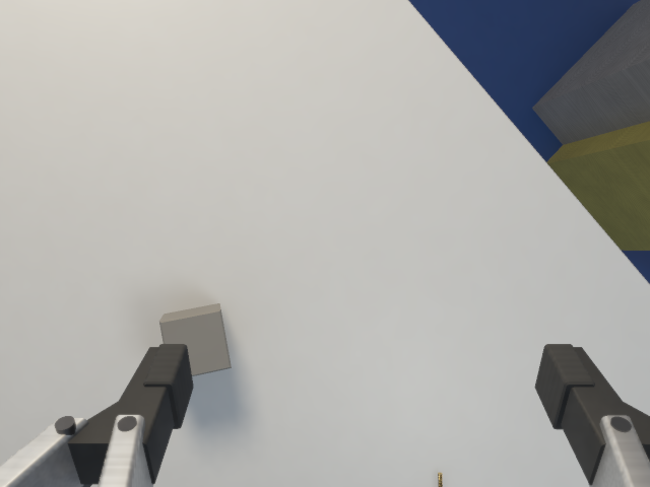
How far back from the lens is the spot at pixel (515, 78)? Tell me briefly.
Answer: Its depth is about 1.375 m.
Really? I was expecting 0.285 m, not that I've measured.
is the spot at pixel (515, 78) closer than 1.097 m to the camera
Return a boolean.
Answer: false
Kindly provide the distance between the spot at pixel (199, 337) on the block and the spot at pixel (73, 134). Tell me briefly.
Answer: The distance is about 0.143 m.
